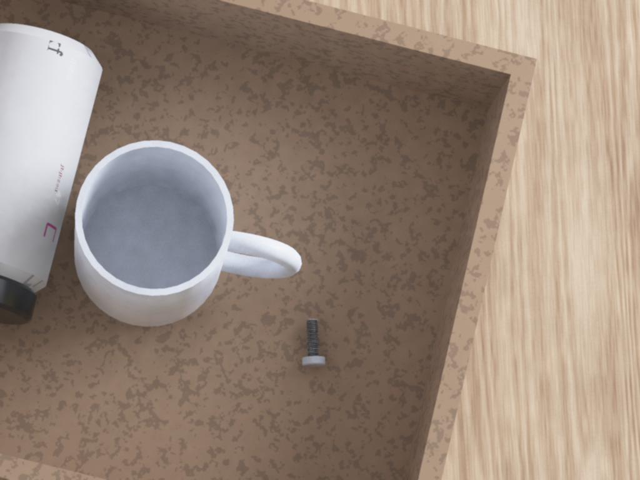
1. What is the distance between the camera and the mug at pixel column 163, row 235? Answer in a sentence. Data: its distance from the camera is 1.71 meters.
The distance between the lens and the mug at pixel column 163, row 235 is 1.71 meters.
